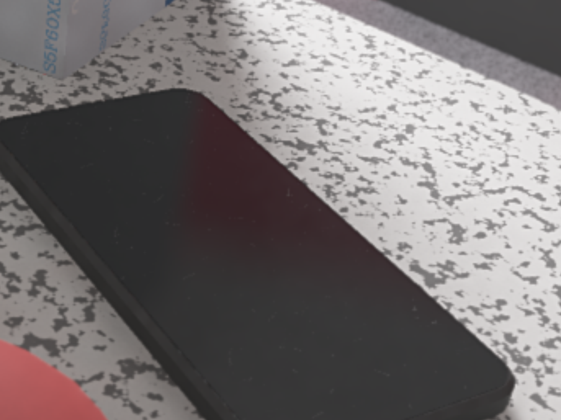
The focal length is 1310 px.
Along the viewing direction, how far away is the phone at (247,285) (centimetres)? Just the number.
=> 30
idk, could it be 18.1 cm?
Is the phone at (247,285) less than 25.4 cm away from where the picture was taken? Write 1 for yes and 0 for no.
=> 0
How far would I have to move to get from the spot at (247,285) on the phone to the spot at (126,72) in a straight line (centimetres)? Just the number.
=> 11.8
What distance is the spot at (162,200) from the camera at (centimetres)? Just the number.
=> 32.4
